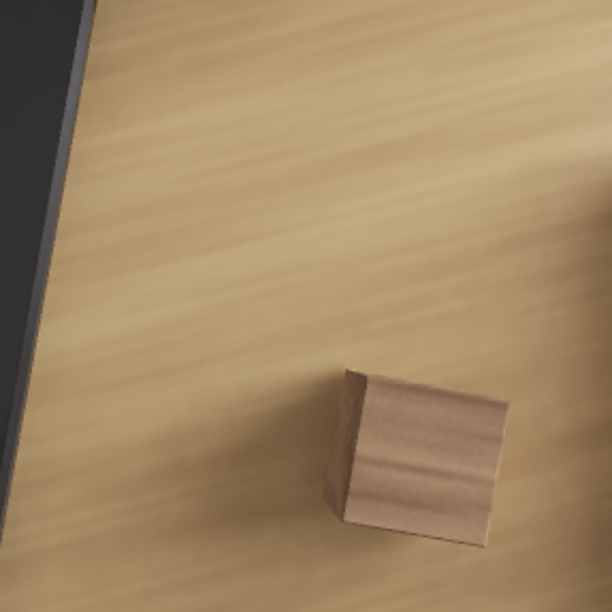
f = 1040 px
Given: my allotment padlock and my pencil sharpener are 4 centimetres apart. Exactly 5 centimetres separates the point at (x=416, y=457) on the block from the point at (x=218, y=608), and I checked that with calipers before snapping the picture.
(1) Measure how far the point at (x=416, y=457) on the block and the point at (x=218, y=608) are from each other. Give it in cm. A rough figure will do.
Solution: 5 centimetres
